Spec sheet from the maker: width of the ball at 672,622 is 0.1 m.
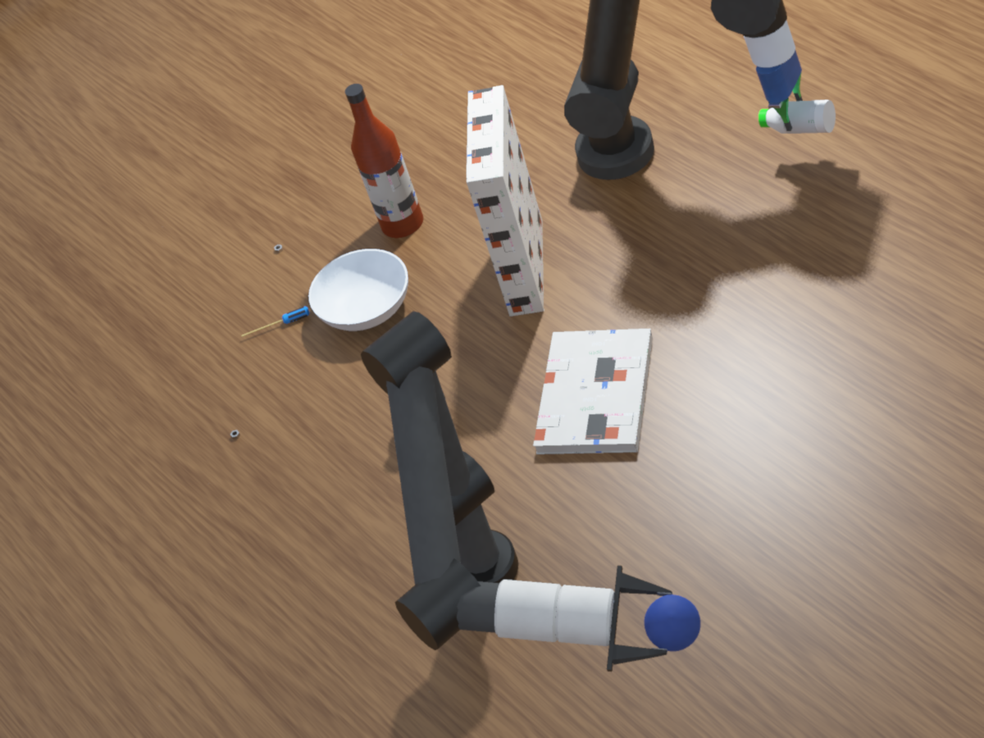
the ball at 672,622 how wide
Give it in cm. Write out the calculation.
Physical size ≈ 10.0 cm (from the question)
So the width is 10.0 cm.
